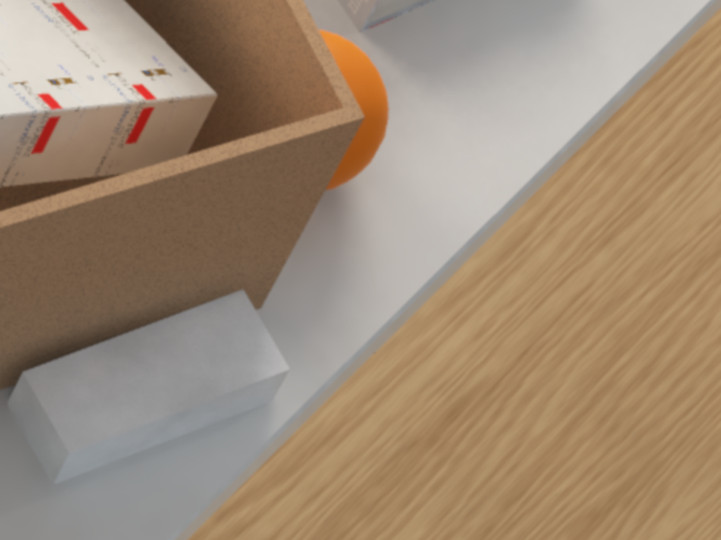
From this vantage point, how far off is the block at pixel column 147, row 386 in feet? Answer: 11 ft
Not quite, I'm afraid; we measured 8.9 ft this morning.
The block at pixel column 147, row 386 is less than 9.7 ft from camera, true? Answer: yes
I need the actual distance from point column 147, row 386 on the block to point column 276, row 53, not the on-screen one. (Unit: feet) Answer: 0.4 ft
